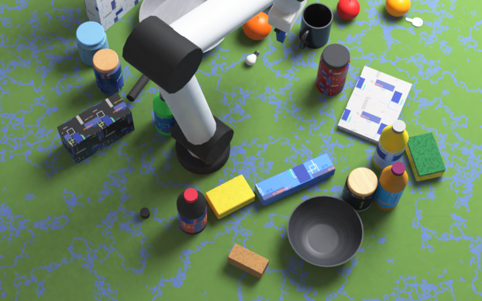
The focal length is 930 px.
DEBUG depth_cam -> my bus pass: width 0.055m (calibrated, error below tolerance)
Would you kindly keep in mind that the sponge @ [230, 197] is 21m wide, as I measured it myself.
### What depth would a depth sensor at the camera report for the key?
2.44m.

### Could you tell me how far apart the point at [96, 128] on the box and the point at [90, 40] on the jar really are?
0.24m.

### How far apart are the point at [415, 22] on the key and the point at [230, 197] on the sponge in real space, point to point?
0.71m.

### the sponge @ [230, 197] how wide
About 0.07m, going by the photo. Is 21m a typo?

